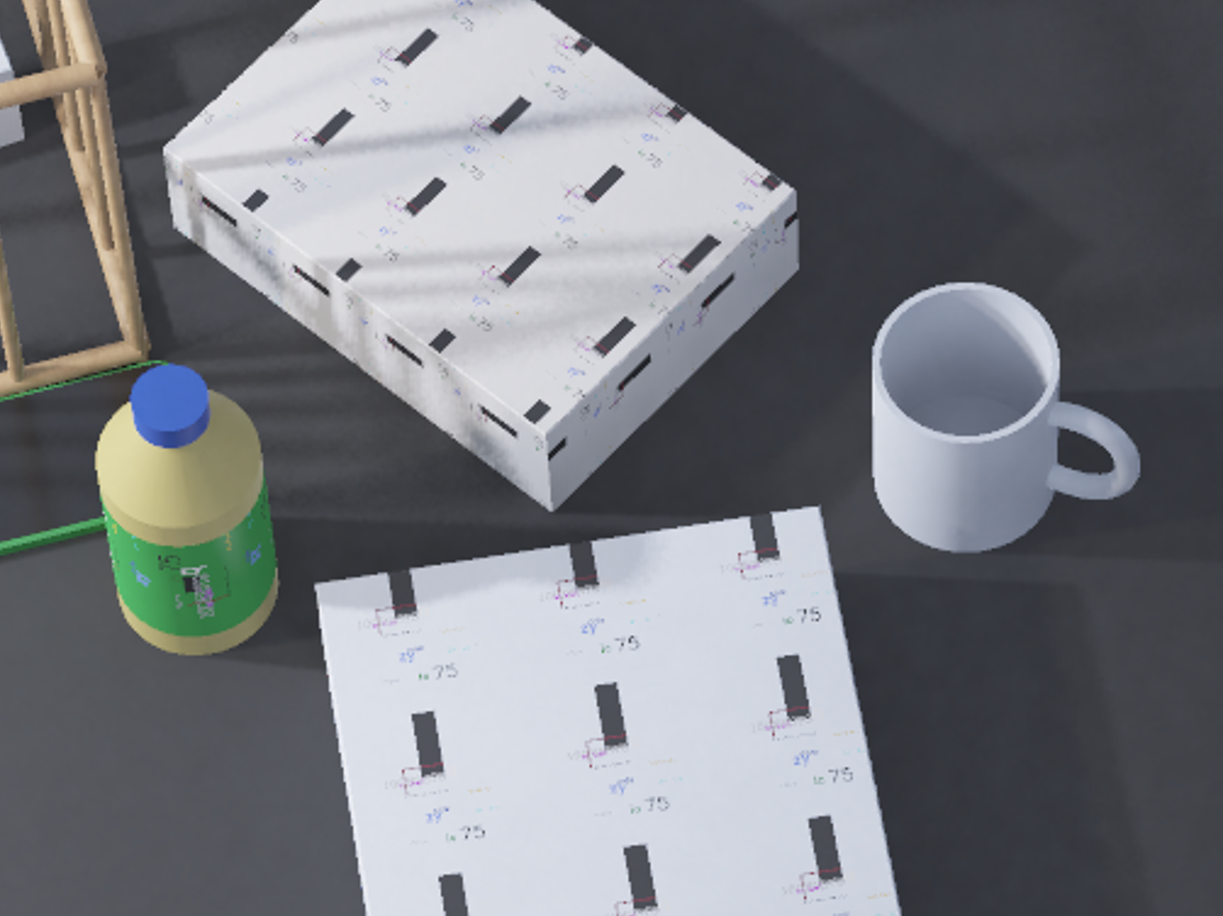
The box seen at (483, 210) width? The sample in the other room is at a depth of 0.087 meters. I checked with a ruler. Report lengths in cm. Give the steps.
Depth ~ 334.3 cm
Edges: (270, 46), (696, 368)
Size in pixels = sqrt((696 - 270)**2 + (368 - 46)**2) = 534 px
Focal length ~ 8240 px
Real size = depth * size in pixels / focal length = 334.3 * 534 / 8240 = 21.7 cm
